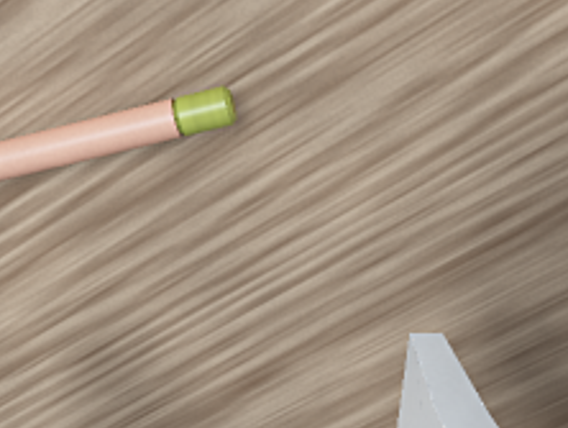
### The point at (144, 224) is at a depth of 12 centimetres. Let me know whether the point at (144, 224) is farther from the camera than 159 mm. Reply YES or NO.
NO

